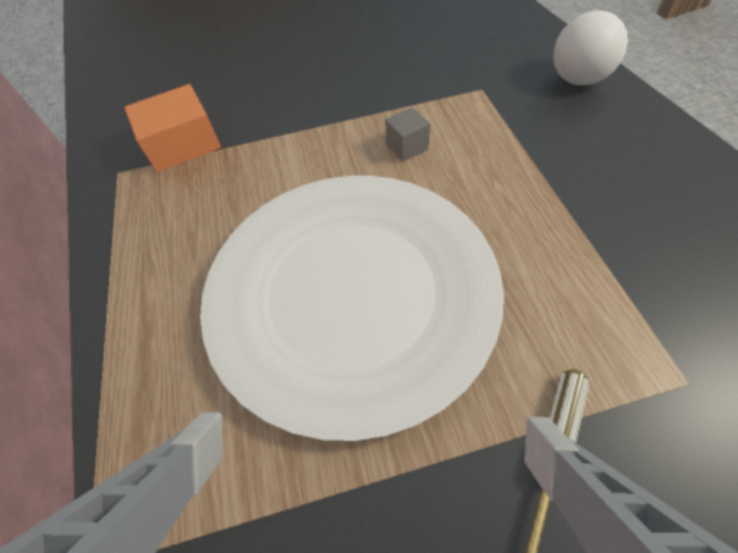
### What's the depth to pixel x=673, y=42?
Roughly 162.9 cm

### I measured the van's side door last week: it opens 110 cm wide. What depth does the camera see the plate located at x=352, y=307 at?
Roughly 31.9 cm

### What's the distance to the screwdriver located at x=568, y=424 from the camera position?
Roughly 25.4 cm

